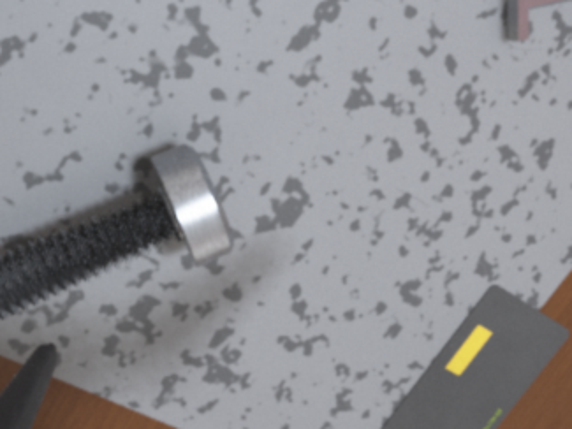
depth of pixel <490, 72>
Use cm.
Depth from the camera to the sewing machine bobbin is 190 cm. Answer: Estimated at 31.2 cm.
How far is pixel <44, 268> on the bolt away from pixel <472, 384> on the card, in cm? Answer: About 20 cm.
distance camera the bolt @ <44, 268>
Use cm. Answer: Somewhere near 25.8 cm.
